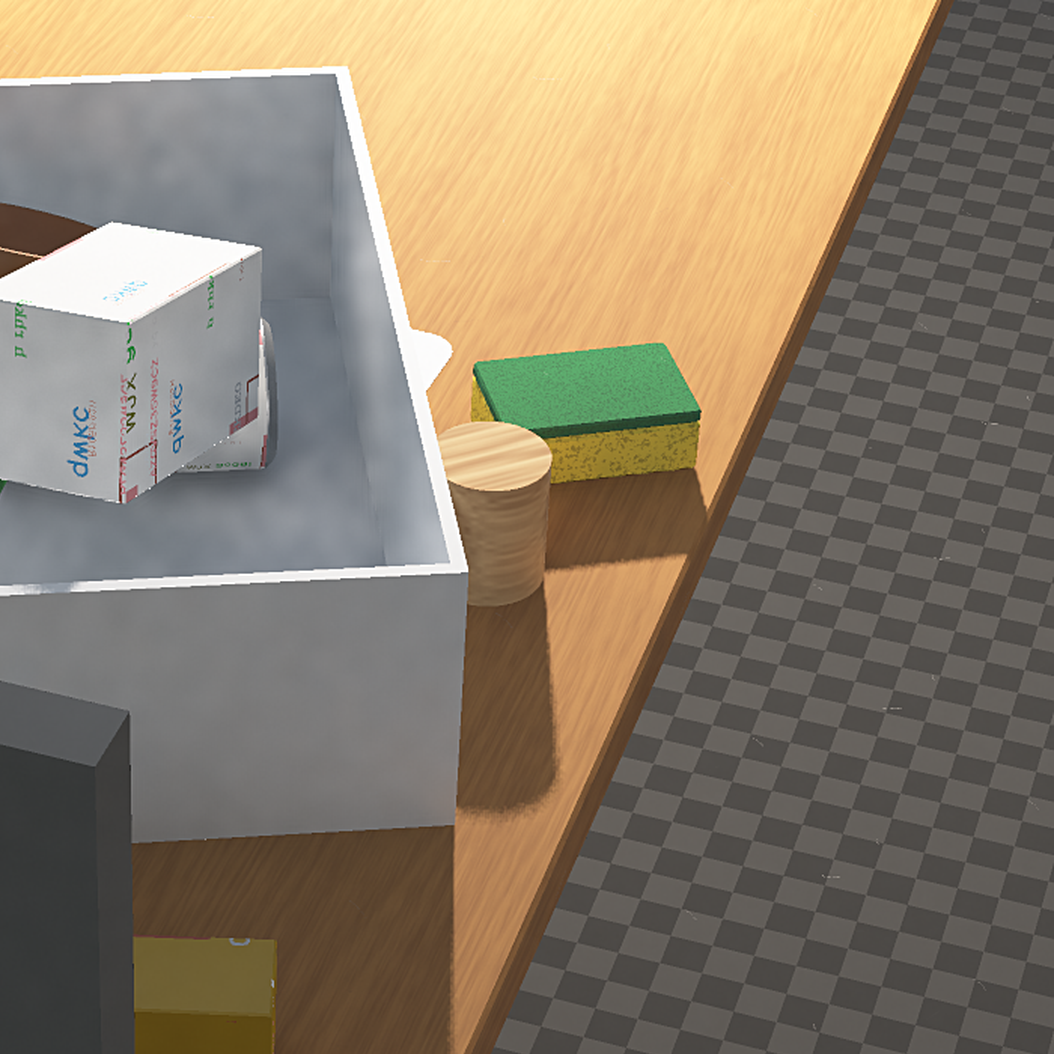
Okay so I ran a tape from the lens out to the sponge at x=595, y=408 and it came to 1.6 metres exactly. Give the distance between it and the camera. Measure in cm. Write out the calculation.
Depth = 160.0 cm (from the question)
There's nothing to calculate: the depth is 160.0 cm.
